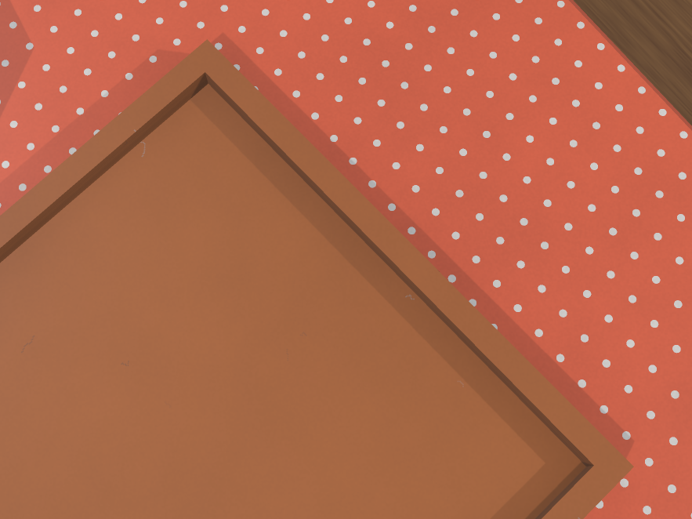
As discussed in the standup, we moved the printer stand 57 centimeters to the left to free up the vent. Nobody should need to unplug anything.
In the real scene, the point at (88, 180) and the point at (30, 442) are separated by 7 centimeters, point to point.
